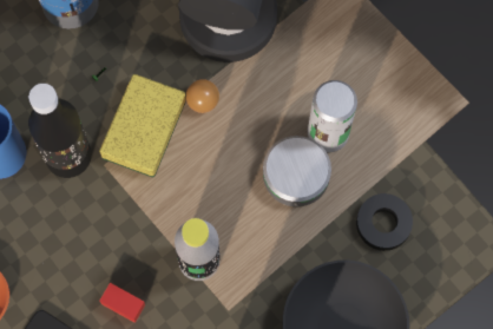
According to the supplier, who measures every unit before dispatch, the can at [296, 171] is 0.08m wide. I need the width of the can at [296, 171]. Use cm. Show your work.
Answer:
Actual size ≈ 8.0 cm, as given
So the width is 8.0 cm.
